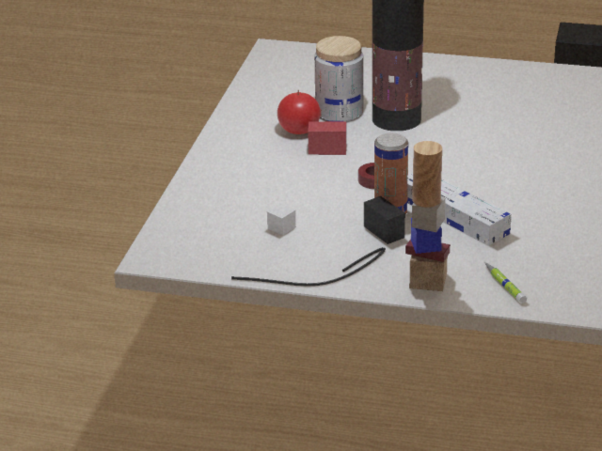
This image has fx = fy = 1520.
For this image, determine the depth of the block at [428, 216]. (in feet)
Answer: 7.1 ft
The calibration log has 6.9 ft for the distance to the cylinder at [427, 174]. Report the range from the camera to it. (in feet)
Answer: 6.9 ft
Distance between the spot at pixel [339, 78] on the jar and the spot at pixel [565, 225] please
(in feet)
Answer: 1.6 ft
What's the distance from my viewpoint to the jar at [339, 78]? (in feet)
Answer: 8.5 ft
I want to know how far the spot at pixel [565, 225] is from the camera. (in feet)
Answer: 7.7 ft
